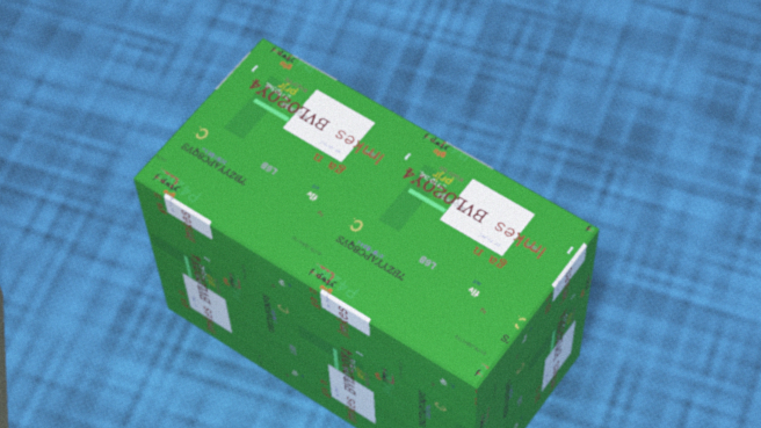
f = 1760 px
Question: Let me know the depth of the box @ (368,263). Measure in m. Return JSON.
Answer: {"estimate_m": 0.491}

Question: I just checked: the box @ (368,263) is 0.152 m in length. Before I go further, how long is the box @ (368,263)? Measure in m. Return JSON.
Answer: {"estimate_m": 0.152}

